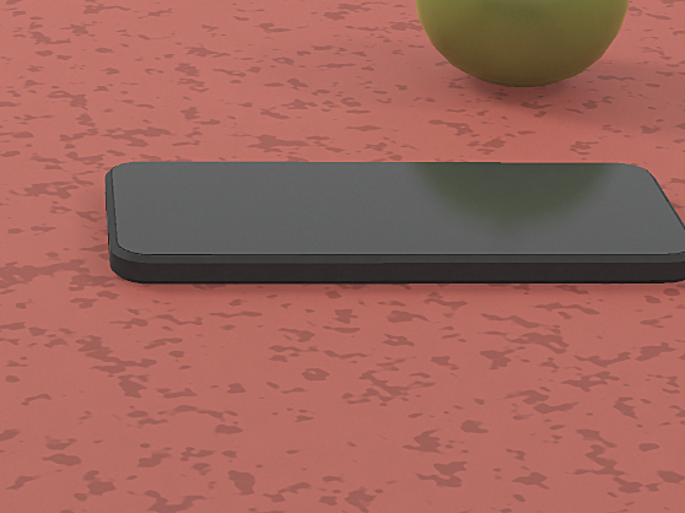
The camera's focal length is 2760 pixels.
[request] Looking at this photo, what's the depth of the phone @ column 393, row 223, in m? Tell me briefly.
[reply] The phone @ column 393, row 223 has a depth from the camera of 0.74 m.
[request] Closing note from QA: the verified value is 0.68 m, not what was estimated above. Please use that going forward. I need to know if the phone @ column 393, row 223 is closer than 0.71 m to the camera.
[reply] Yes
